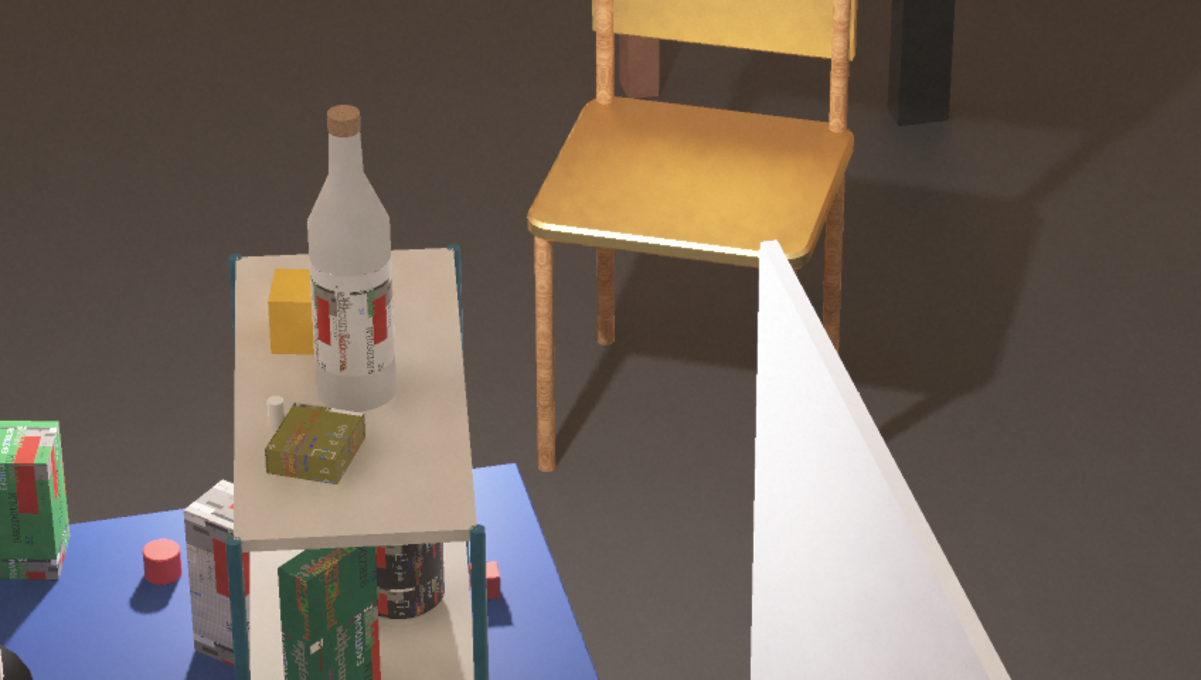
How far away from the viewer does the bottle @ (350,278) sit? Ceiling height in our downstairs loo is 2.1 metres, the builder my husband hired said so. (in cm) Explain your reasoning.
Real size: about 7.4 cm
Edges: (309, 260), (389, 256)
Apparent size = sqrt((389 - 309)^2 + (260 - 256)^2) = 80 px
Focal length: about 3730 px
Distance from the camera = focal length * real size / apparent size = 3730 * 7.4 / 80 = 345.0 cm
